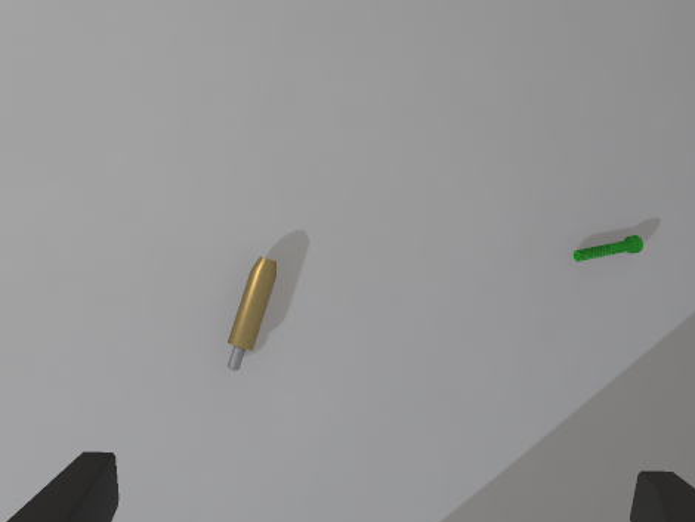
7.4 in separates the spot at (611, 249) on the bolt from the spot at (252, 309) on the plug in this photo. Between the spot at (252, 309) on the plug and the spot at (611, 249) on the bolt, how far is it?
7.4 in
